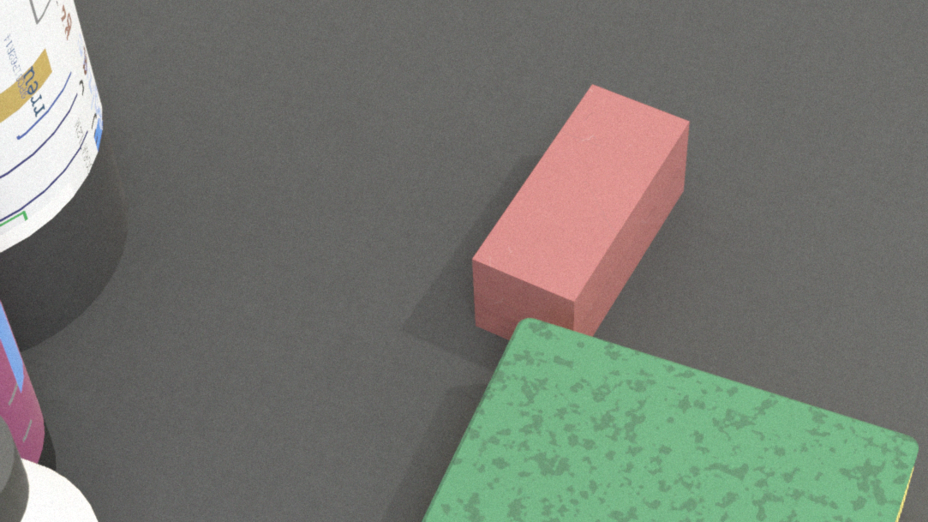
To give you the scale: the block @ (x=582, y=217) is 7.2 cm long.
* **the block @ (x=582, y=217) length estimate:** 7.2 cm
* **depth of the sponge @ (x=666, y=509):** 45.1 cm
